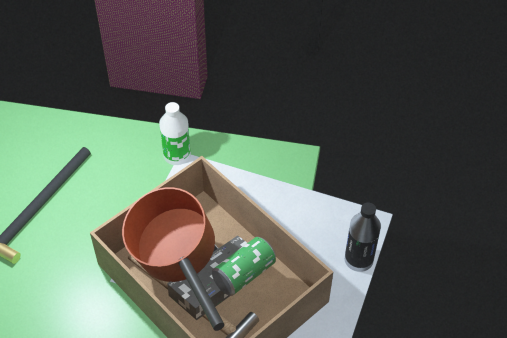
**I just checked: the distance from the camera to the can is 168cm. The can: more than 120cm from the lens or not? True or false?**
true

